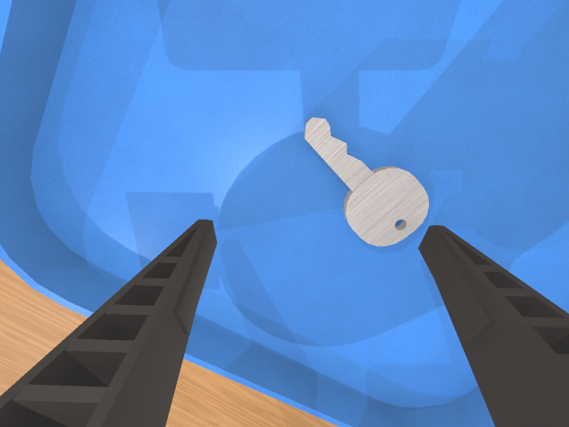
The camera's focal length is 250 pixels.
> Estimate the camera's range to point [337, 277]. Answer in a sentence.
Point [337, 277] sits 9.9 cm from the camera.
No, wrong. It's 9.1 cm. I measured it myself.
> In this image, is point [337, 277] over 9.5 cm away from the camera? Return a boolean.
False
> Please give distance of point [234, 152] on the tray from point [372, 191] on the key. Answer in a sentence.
From point [234, 152] on the tray to point [372, 191] on the key it is 4.3 cm.
